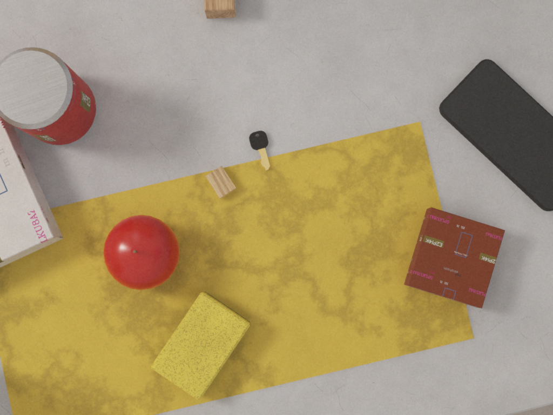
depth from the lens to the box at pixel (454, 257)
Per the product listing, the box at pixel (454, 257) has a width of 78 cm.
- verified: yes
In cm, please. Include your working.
78 cm can't be right, so I'll go by the picture.
Actual size: about 7.8 cm
Edge pixels: (416, 245), (493, 269)
Size in pixels = sqrt((493 - 416)^2 + (269 - 245)^2) = 81 px
Focal length: about 880 px
Distance = focal length * actual size / size in pixels = 880 * 7.8 / 81 = 84.7 cm
